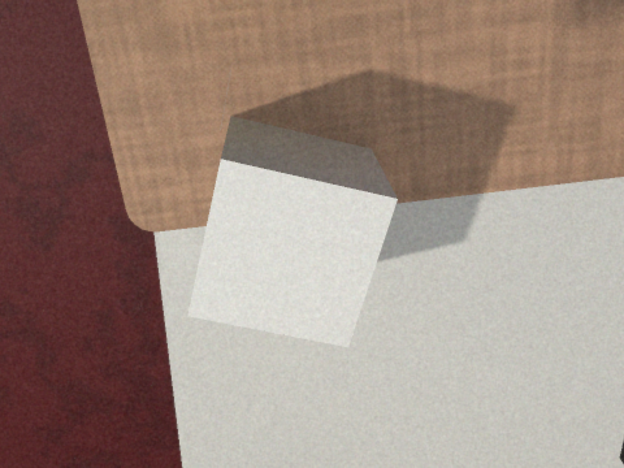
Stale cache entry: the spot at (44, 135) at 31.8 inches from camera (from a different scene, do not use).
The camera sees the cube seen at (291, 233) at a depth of 8.1 inches.
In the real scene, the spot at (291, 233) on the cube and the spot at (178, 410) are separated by 5.5 inches, point to point.
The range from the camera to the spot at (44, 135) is 35 inches.
